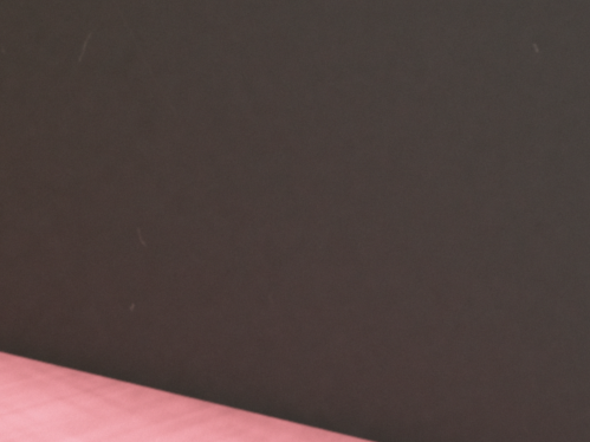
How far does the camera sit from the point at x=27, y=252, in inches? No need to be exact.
9 in
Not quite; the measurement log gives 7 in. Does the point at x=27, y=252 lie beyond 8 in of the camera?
no
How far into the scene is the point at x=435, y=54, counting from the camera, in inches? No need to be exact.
5 in
